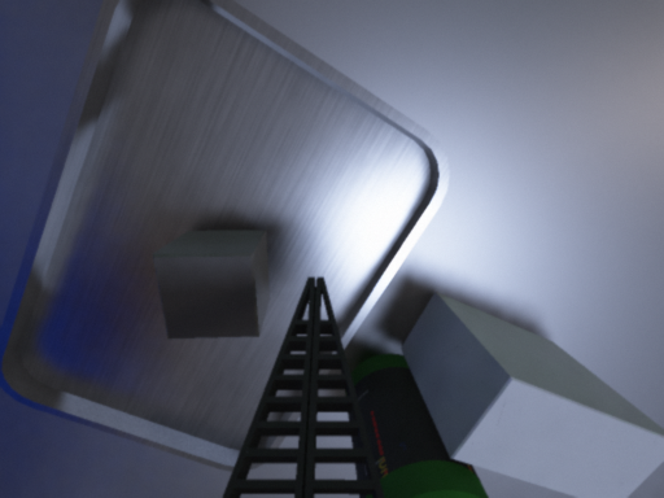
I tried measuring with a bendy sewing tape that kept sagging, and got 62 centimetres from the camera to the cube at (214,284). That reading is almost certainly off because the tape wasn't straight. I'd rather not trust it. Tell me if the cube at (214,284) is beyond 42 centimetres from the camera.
No.
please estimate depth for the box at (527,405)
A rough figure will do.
About 14 centimetres.
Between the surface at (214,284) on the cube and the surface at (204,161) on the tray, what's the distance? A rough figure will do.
About 8 centimetres.
